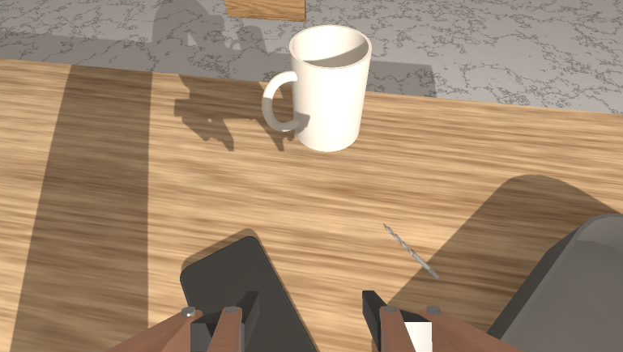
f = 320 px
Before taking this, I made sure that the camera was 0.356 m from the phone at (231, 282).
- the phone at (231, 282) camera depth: 0.356 m.
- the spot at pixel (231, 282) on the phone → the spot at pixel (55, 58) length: 2.817 m.
